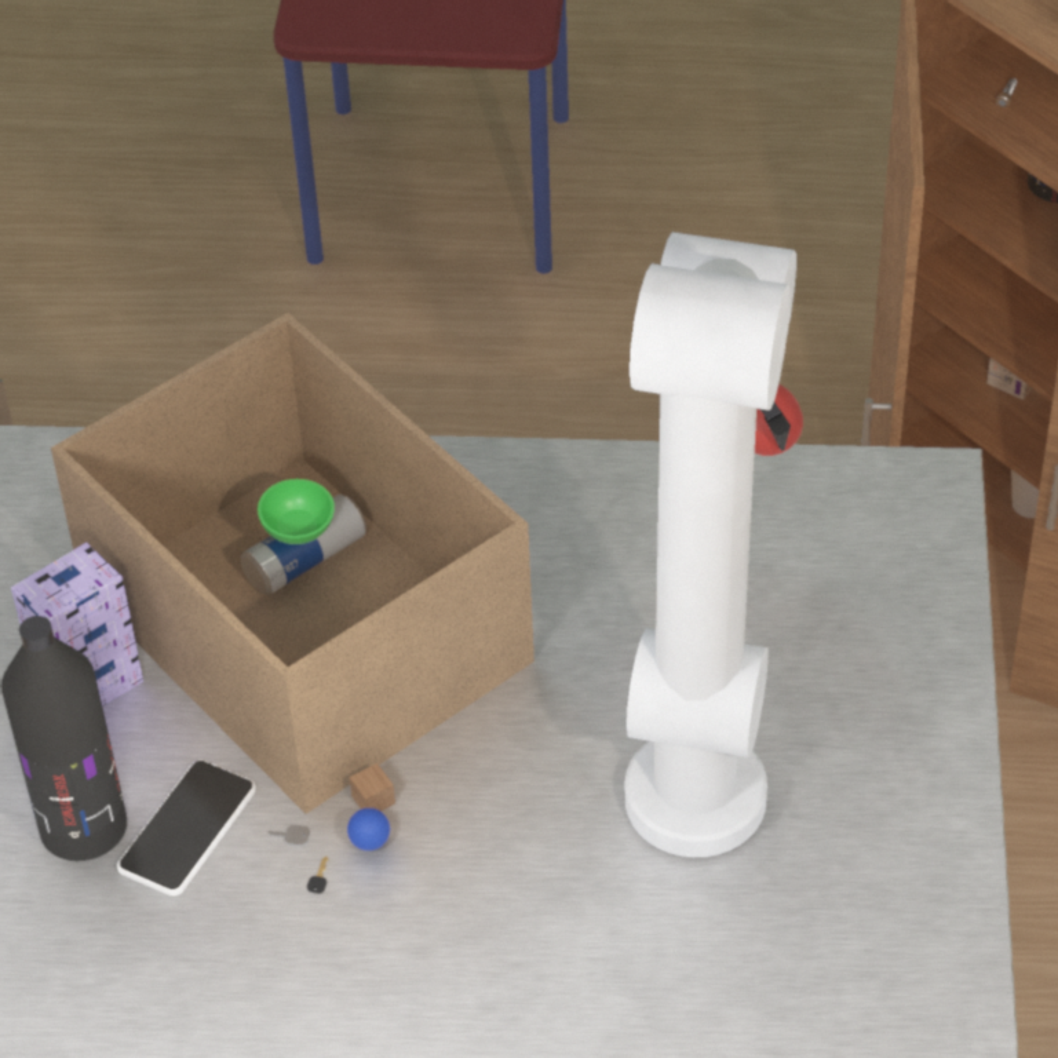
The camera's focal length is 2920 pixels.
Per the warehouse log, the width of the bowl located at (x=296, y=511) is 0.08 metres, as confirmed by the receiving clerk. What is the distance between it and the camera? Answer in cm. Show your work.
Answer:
Physical span = 8.0 cm (as stated)
Edges: (258, 511), (332, 511)
Span in pixels = 332 - 258 = 74 px
Depth = focal length × physical span / span in pixels = 2920 × 8.0 / 74 = 315.7 cm
